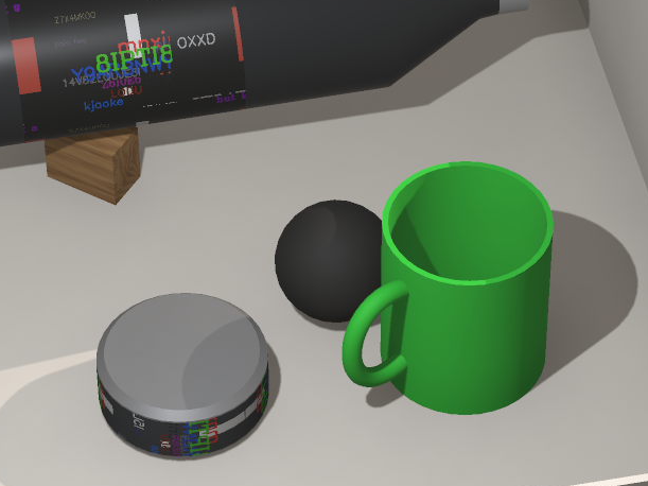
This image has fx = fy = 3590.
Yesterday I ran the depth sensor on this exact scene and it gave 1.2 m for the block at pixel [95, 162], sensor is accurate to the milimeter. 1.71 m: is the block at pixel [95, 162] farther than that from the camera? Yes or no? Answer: No.
